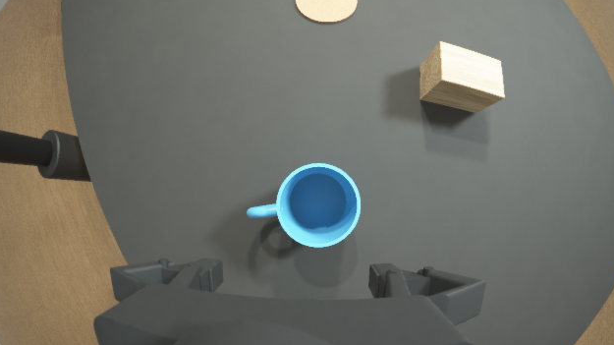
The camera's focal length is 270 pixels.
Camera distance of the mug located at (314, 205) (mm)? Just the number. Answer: 310
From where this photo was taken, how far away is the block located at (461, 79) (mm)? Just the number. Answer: 248
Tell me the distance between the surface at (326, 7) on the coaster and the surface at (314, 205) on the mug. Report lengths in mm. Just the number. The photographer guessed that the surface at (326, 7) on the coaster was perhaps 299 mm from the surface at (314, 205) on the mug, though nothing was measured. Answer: 277
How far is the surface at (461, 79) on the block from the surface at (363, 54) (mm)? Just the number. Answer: 134
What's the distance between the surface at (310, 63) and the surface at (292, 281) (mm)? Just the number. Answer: 278
